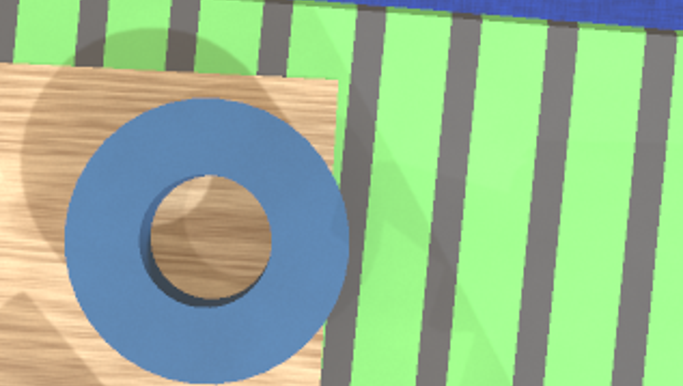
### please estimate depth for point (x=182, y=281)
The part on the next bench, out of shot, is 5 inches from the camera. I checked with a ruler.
about 9.4 inches

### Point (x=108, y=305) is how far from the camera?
about 8.6 inches

